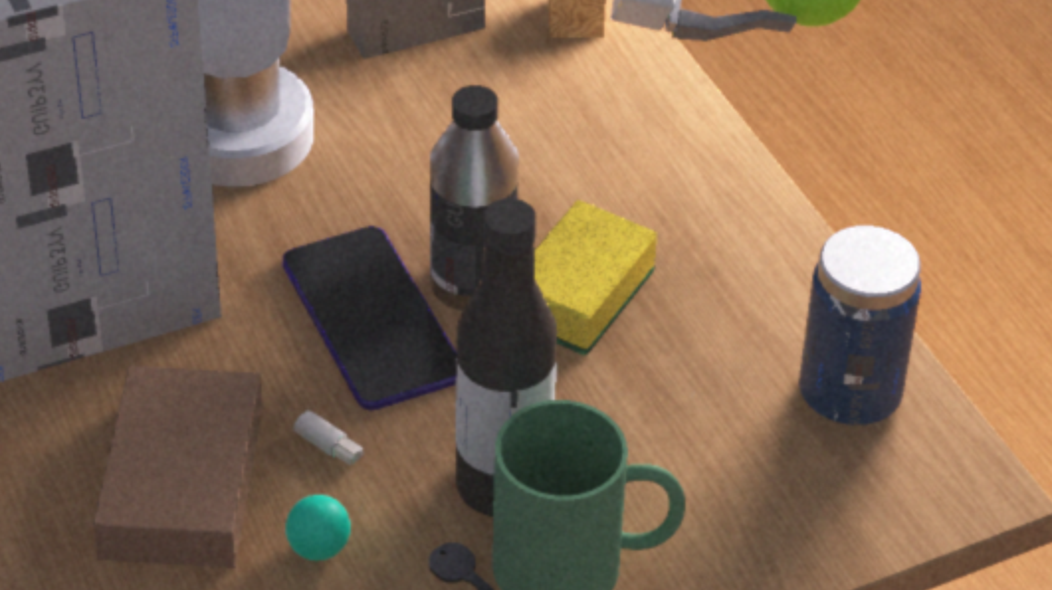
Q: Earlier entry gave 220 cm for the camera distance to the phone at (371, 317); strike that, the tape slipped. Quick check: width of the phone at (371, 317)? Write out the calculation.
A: Distance ≈ 177.2 cm
Edges: (326, 342), (418, 292)
Span in pixels = √((418 - 326)² + (342 - 292)²) = 105 px
Focal length ≈ 2650 px
True span = distance · span in pixels / focal length = 177.2 · 105 / 2650 = 7.0 cm
